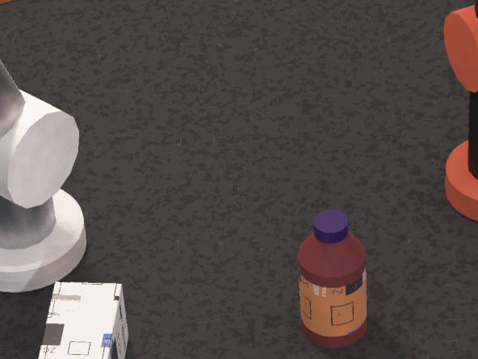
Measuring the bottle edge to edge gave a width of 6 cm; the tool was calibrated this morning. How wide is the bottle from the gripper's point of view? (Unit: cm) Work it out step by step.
Real span = 6.0 cm (your figure)
No estimate is needed, so the answer is 6.0 cm.
